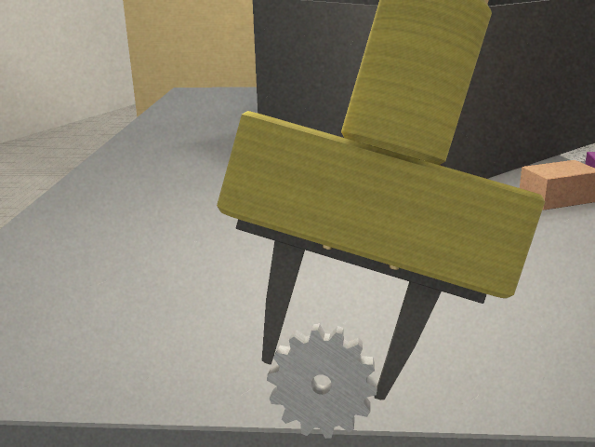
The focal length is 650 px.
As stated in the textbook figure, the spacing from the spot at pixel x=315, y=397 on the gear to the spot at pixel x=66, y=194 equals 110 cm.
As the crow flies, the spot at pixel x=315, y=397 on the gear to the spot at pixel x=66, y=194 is 110 cm.
